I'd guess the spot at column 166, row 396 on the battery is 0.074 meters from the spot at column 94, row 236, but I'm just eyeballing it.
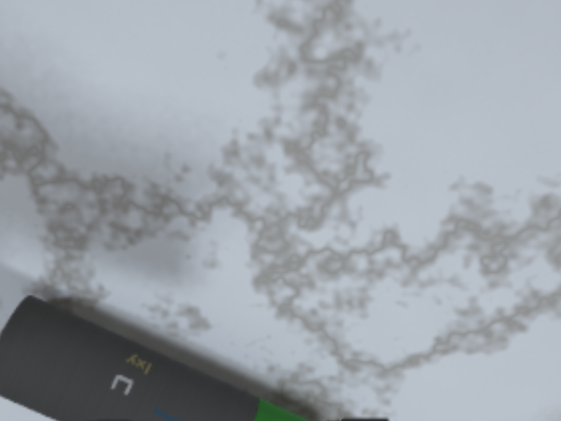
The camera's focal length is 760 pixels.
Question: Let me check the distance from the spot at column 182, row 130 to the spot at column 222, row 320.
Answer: Just about 0.04 meters.

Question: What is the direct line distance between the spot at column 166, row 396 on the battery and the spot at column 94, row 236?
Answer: The distance is about 0.035 meters.

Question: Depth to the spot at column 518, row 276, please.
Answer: Roughly 0.143 meters.

